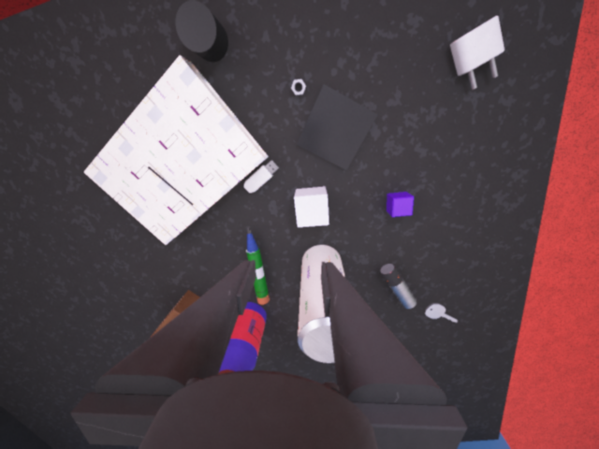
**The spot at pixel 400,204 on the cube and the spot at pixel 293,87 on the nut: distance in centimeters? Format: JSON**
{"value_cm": 17}

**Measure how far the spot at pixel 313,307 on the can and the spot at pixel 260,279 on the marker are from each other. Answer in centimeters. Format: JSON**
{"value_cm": 13}

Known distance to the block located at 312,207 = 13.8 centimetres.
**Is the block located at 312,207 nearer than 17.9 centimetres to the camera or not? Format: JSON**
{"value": true}

